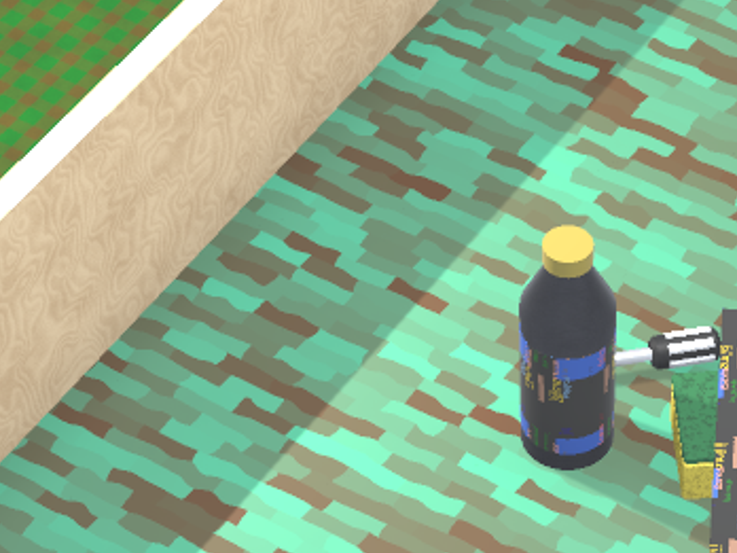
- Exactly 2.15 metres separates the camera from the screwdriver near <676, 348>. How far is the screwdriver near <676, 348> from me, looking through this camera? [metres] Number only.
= 2.15
